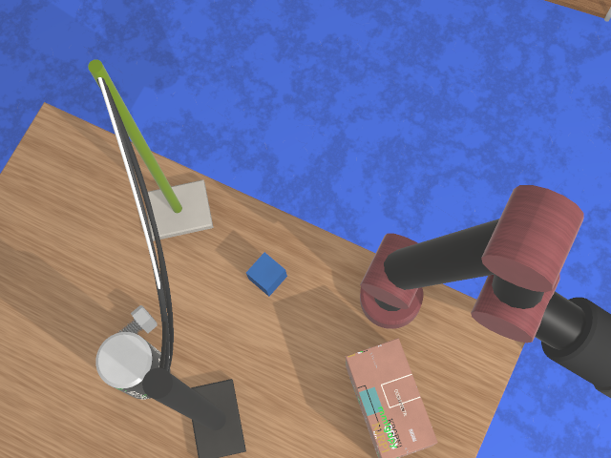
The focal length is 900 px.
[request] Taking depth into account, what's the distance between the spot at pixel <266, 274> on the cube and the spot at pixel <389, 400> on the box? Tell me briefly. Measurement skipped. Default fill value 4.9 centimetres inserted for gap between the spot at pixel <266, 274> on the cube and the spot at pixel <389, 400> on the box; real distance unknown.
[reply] Roughly 22.6 centimetres.
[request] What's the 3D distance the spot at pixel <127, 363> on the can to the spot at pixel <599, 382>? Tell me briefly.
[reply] ~51.6 centimetres
